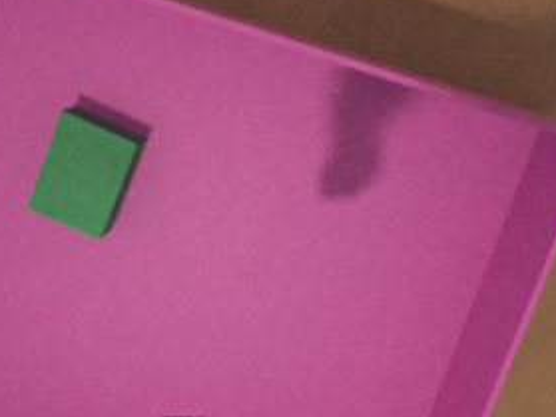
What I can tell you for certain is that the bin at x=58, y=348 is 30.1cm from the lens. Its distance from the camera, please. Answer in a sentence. The bin at x=58, y=348 sits 30.1cm from the camera.
